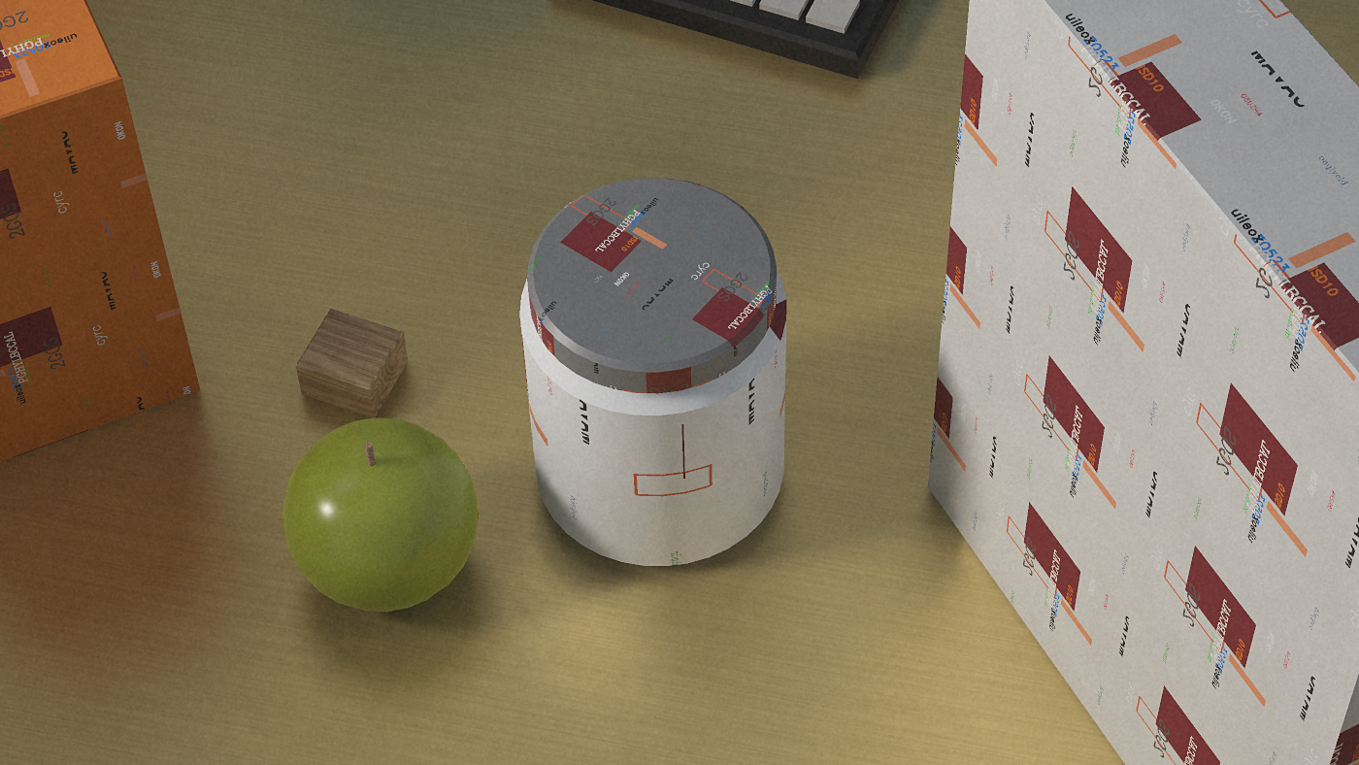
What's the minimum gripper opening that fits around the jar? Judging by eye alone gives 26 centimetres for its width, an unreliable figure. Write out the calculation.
Distance from the camera ≈ 94.2 cm
Opposite edges: (525, 371), (784, 371)
Size in pixels = 784 - 525 = 259 px
Focal length ≈ 2940 px
Real size = distance from the camera × size in pixels / focal length = 94.2 × 259 / 2940 = 8.3 cm
